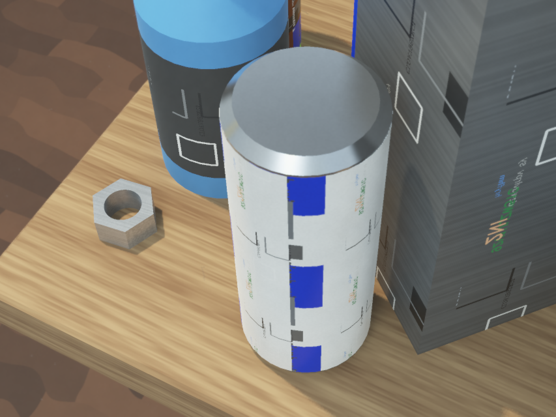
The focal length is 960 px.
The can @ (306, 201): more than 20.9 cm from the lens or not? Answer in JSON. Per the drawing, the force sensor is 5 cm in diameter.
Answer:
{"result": true}
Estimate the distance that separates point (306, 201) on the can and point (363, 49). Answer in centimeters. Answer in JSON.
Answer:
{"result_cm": 7.4}
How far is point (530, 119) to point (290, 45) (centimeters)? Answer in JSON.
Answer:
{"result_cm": 19.4}
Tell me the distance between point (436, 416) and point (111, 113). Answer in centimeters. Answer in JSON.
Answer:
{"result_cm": 113}
